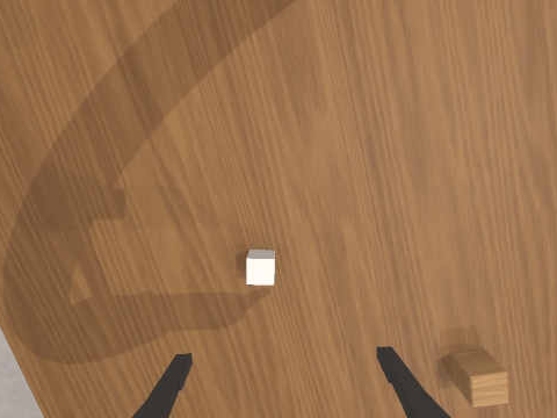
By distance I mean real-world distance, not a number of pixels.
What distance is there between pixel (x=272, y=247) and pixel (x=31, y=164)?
about 234 millimeters

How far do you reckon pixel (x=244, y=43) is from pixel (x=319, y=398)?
about 357 millimeters

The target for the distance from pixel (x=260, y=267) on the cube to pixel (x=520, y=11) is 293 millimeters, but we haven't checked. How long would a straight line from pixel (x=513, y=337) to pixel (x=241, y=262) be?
about 286 millimeters

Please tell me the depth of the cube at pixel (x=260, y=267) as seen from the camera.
about 268 millimeters

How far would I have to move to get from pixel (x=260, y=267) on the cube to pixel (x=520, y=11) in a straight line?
about 307 millimeters

